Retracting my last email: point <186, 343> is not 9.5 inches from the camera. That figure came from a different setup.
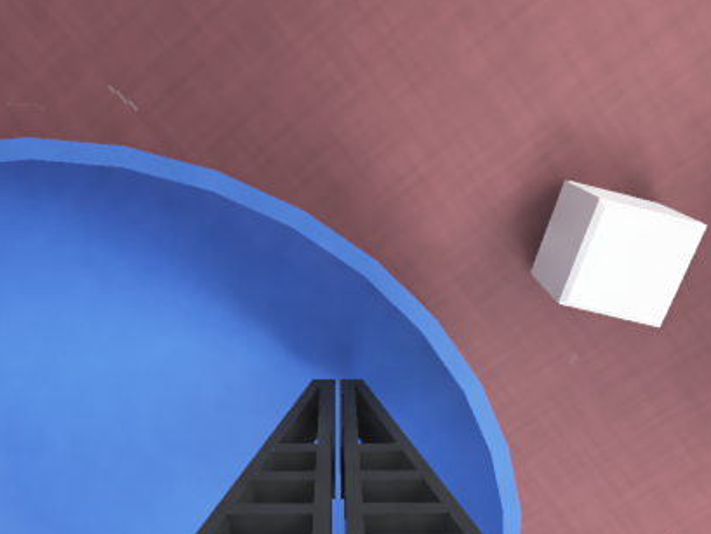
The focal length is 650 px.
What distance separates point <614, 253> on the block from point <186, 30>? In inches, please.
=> Roughly 3.5 inches in a straight line.
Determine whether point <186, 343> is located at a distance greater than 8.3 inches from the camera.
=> no
